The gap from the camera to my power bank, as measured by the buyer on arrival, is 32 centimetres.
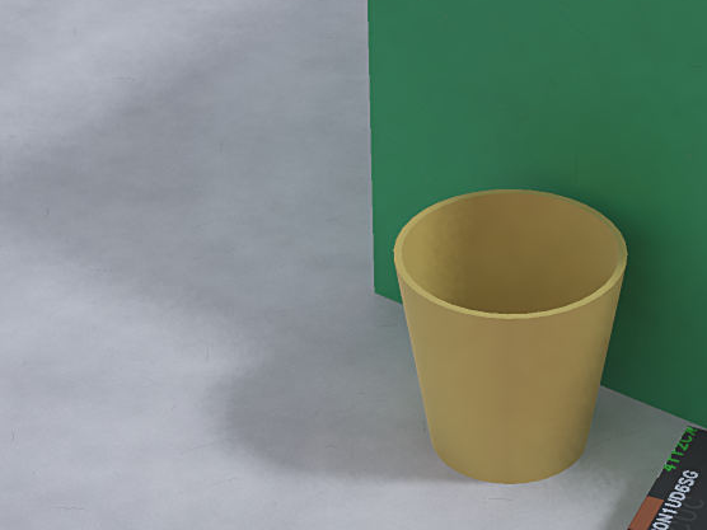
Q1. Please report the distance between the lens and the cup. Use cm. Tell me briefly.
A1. I'd estimate 112.6 centimetres.

